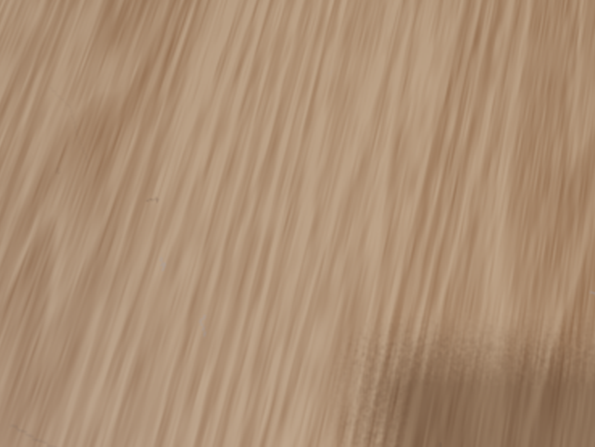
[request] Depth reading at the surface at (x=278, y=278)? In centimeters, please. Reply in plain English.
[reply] Approximately 20.6 cm.
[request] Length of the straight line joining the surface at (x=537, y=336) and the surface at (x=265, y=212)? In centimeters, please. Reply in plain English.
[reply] Looks like 6.3 cm.
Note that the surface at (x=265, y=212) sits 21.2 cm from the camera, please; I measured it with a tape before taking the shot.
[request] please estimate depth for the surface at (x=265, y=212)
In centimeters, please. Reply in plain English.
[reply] The depth is 21.2 cm.
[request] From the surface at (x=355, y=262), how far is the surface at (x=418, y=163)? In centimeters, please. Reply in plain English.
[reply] Straight line: 2.8 cm.
